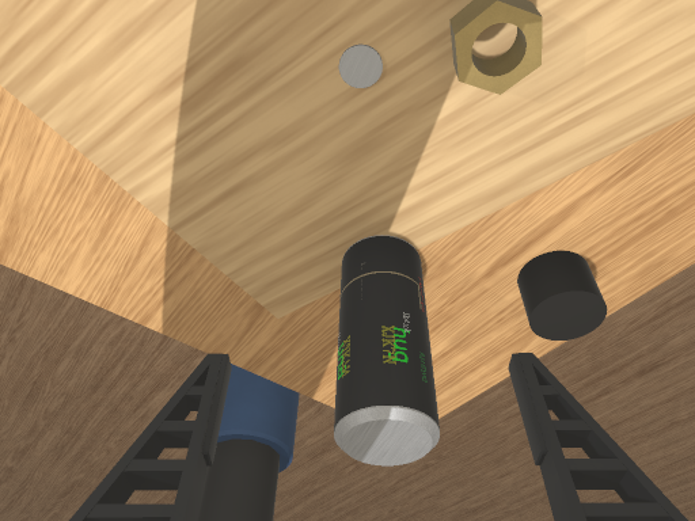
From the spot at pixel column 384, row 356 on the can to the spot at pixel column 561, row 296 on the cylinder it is 0.13 m.
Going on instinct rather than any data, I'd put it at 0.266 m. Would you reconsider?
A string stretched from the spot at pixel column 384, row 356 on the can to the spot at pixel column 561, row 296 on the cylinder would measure 0.13 m.
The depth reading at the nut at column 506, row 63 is 0.264 m.
